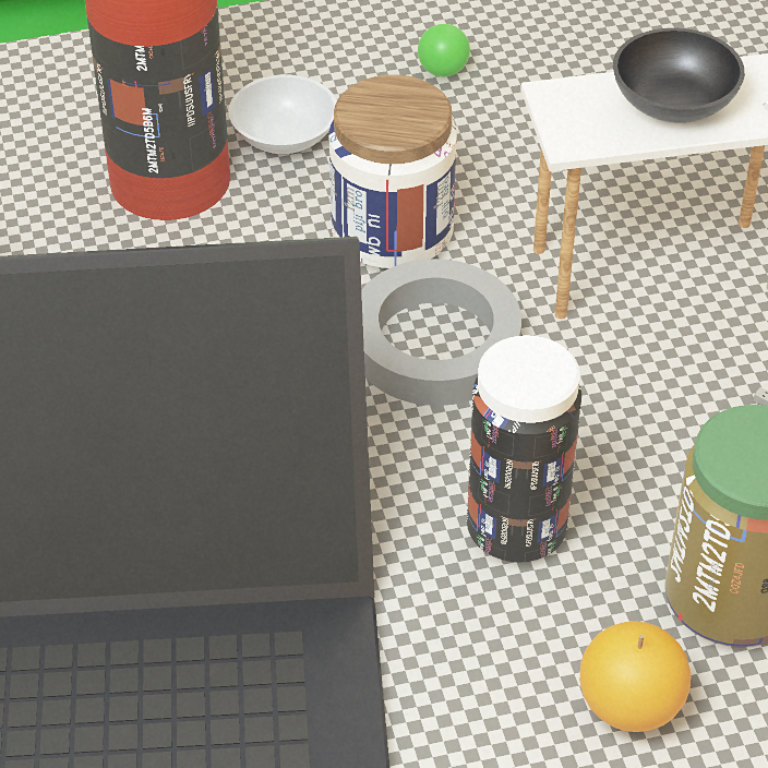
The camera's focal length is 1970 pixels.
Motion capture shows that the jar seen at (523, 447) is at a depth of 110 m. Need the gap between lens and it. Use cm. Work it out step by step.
110 m can't be right, so I'll go by the picture.
Actual size ~ 6.0 cm
Edges: (471, 446), (575, 451)
Apparent size = sqrt((575 - 471)**2 + (451 - 446)**2) = 104 px
Distance = focal length * actual size / apparent size = 1970 * 6.0 / 104 = 113.7 cm
